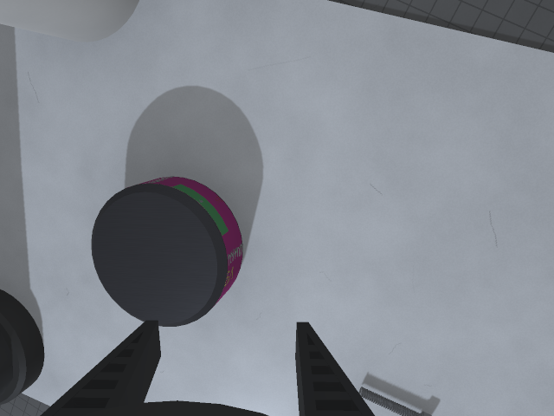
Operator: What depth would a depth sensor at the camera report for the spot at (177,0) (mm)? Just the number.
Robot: 236
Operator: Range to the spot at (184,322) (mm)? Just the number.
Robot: 241
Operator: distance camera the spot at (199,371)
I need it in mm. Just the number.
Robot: 286
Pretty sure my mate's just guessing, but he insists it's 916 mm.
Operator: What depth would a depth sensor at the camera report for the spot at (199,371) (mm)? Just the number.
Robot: 286
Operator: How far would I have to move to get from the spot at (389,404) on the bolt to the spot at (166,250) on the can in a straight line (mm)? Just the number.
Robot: 158
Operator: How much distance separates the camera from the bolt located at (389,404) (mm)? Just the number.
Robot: 250
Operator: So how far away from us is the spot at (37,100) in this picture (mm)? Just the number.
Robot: 272
